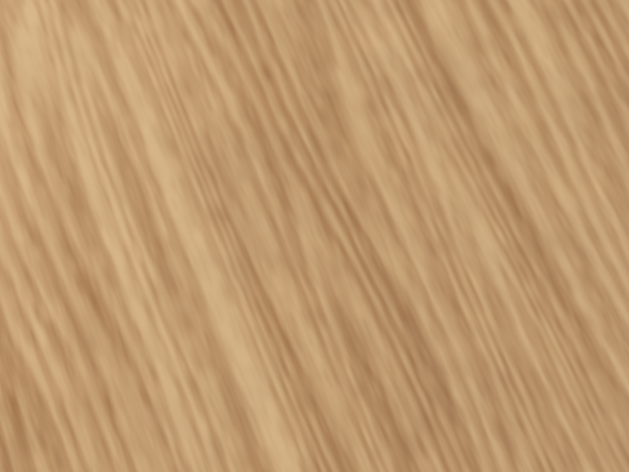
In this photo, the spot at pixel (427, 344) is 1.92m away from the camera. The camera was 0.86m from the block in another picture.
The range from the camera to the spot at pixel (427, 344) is 1.92m.
